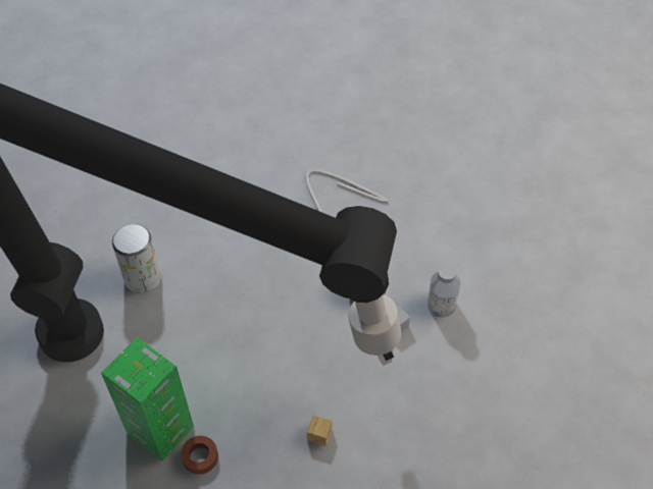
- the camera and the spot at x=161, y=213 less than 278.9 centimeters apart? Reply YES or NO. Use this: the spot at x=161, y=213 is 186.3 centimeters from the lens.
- YES
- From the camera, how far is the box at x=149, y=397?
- roughly 141.6 centimeters
